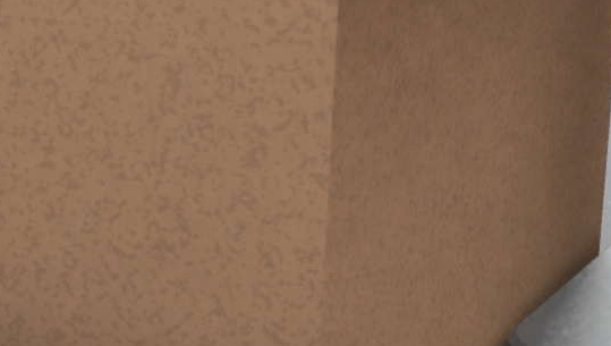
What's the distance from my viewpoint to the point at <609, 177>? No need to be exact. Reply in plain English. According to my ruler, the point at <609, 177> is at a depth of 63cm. The depth is 63cm.
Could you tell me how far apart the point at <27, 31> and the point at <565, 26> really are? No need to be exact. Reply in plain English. I get 16cm.
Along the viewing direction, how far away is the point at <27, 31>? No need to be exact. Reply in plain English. That's 36cm.
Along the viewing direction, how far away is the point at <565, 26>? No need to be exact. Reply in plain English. 49cm from the camera.
